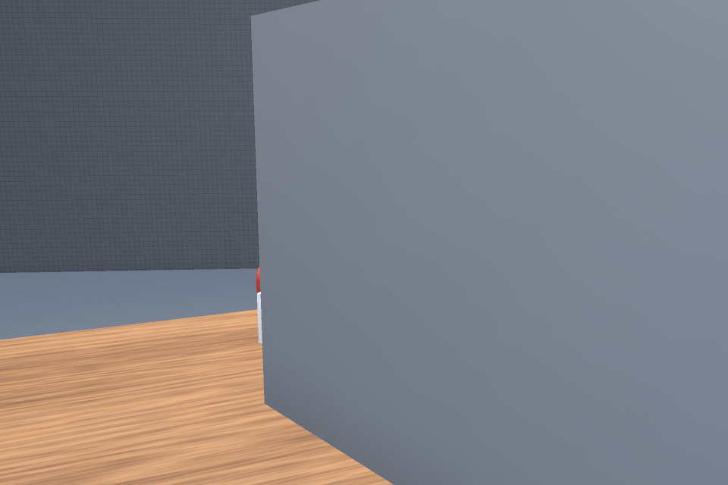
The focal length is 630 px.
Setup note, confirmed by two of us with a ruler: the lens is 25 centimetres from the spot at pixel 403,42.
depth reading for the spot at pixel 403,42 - 25 centimetres
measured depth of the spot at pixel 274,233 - 34 centimetres
